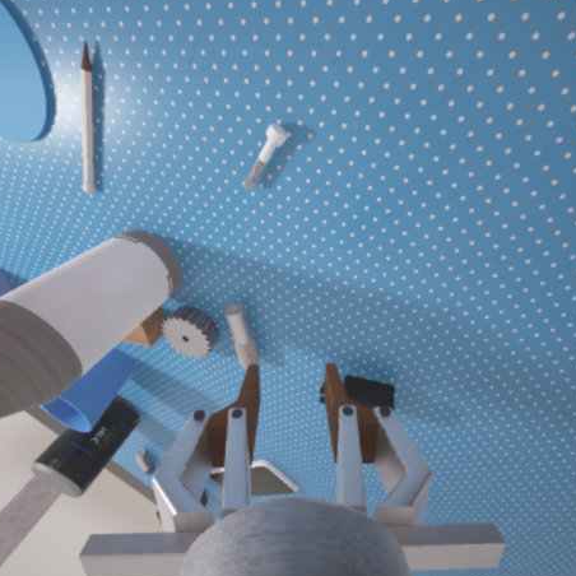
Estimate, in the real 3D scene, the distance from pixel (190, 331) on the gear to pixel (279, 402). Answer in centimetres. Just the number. 13
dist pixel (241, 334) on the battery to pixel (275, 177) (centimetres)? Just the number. 14
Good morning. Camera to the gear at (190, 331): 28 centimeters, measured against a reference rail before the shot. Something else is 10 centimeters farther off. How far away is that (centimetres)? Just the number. 38
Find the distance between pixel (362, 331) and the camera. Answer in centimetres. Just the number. 24
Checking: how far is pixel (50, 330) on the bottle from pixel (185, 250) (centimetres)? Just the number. 11
